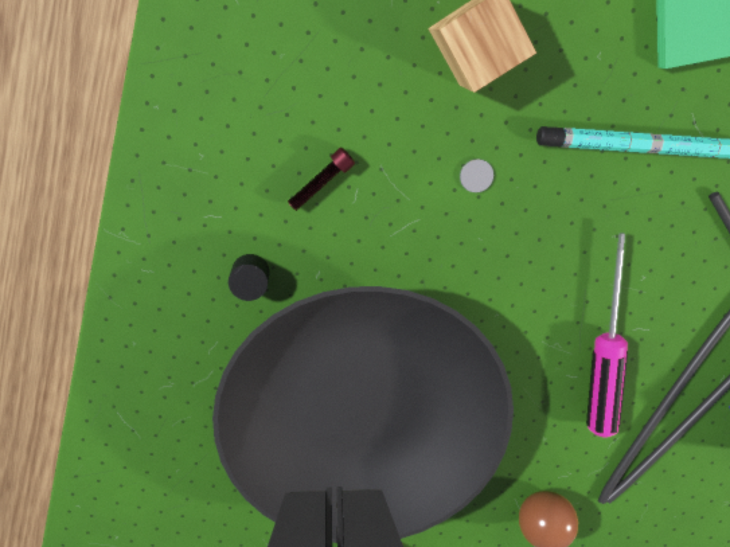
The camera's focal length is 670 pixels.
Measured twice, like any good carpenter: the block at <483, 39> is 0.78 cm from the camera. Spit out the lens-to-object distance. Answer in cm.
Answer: I think there's been a mix-up: it looks like 31.9 cm, not 0.78 cm.
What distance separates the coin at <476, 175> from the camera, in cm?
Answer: ~37.7 cm.
